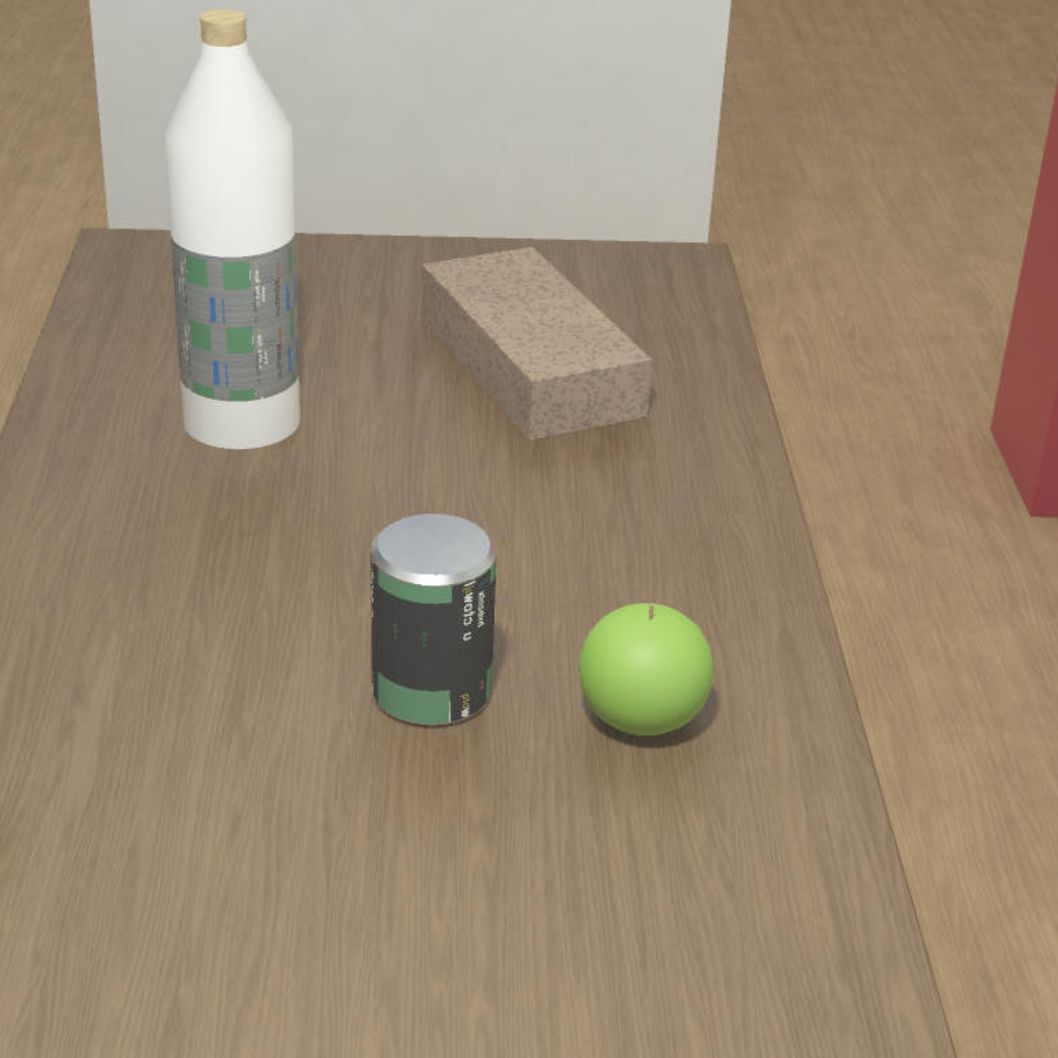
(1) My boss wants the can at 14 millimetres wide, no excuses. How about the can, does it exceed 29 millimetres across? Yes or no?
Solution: yes
